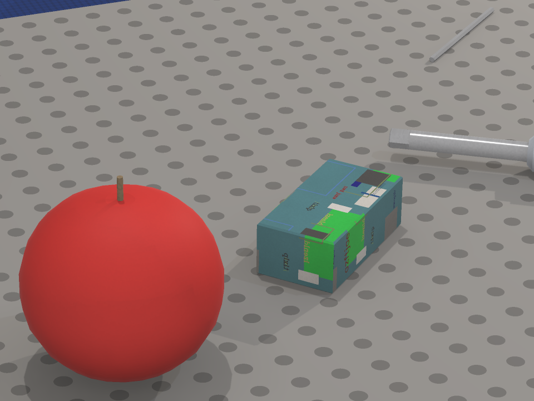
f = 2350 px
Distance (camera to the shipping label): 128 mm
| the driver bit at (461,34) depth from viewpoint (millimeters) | 1260 |
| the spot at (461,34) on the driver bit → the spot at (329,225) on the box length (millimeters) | 265 |
